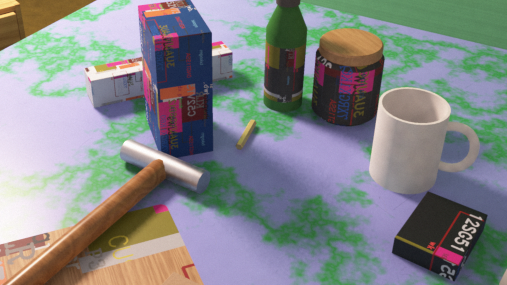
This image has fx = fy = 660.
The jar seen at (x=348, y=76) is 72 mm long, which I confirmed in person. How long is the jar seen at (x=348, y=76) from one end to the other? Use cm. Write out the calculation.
Actual span: about 7.2 cm (from the question)
There's nothing to calculate: the length is 7.2 cm.
